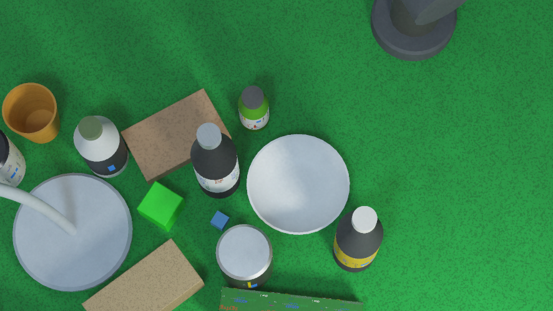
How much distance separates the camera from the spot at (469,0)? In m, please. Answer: ~1.7 meters
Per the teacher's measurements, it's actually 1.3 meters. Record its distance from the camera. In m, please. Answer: 1.3 meters
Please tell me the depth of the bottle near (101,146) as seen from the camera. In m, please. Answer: ~1.16 meters
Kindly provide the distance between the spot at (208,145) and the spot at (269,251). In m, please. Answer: ~0.14 meters
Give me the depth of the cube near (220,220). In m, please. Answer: ~1.22 meters
